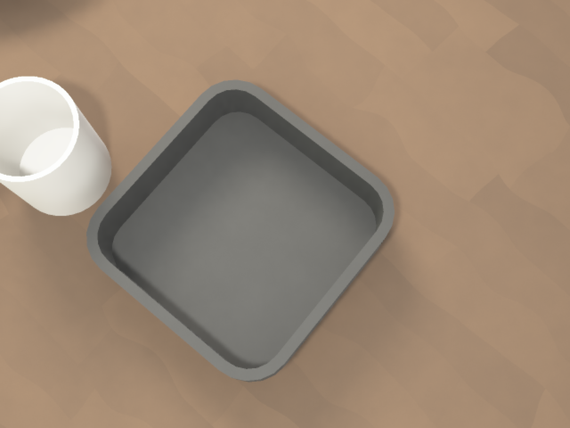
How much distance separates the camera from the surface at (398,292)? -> 496 millimetres
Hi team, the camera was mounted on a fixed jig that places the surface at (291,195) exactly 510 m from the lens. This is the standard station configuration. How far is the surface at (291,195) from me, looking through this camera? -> 510 m can't be right. It looks like about 509 millimetres.
